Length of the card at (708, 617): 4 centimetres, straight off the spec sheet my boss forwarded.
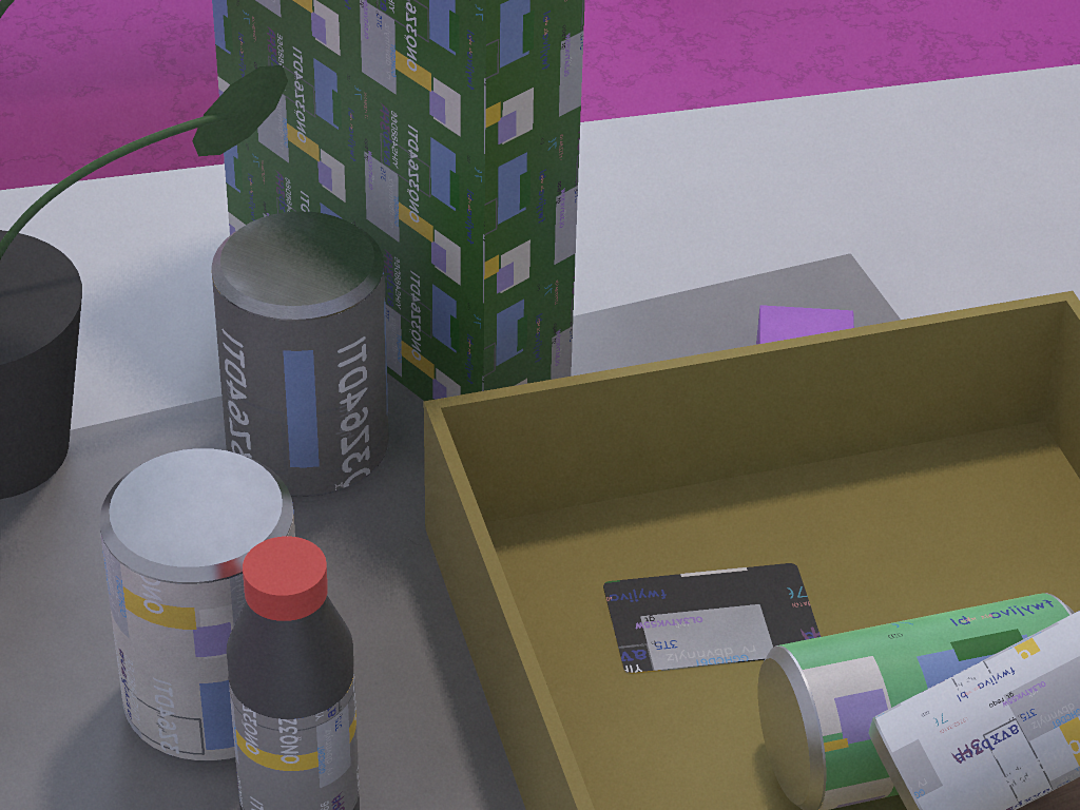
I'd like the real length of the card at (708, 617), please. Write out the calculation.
Actual span = 4.0 cm (from the question)
So the length is 4.0 cm.
